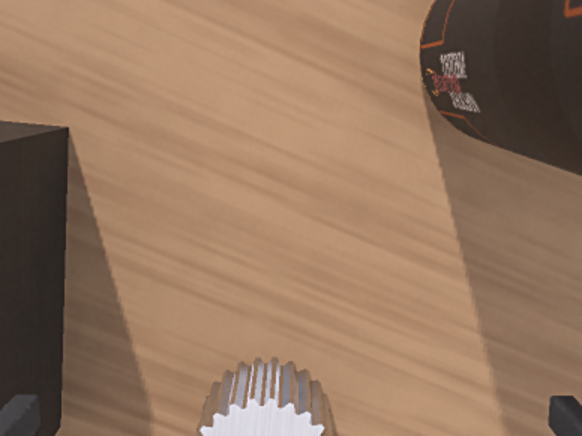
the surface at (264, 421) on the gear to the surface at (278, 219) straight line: 5.6 cm.
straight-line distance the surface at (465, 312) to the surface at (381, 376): 3.3 cm.
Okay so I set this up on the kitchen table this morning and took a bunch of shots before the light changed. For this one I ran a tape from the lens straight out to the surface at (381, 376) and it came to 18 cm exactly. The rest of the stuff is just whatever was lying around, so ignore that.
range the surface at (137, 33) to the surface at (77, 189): 5 cm.
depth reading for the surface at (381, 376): 18 cm.
